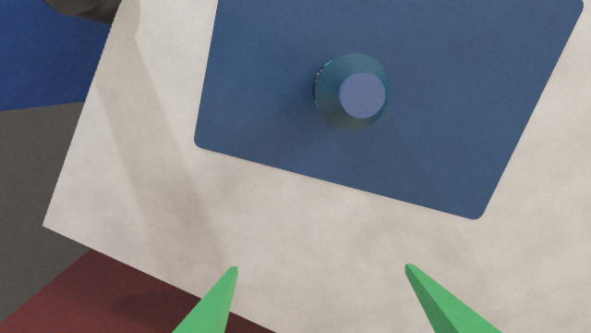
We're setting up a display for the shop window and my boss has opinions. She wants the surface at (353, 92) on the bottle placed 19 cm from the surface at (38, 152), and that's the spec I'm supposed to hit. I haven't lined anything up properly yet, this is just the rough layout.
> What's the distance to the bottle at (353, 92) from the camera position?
About 20.6 cm
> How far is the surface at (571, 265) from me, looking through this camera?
About 39.2 cm
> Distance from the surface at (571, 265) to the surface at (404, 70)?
About 33.7 cm
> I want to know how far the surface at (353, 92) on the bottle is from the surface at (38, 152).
About 159.3 cm
